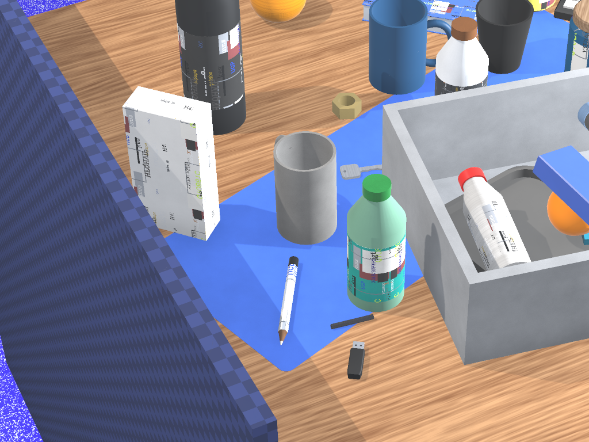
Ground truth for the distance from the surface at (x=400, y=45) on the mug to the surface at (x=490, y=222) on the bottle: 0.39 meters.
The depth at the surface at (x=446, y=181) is 2.17 meters.
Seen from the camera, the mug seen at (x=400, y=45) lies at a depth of 2.26 meters.
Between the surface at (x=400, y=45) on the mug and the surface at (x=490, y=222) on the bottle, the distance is 0.39 meters.
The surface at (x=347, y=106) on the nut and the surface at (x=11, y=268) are 0.62 meters apart.
